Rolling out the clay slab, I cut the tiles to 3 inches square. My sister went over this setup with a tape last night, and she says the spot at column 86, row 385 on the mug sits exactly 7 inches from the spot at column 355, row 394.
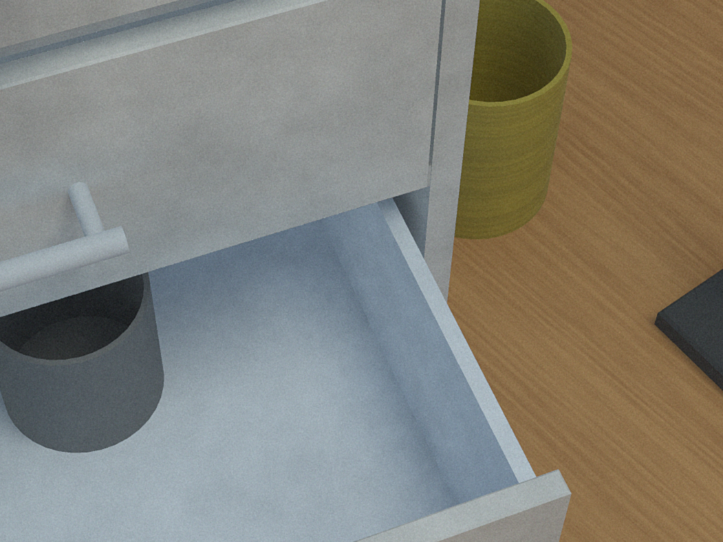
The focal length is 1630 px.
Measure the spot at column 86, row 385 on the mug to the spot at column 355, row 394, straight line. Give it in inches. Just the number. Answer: 7
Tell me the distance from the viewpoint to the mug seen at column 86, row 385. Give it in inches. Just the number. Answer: 37
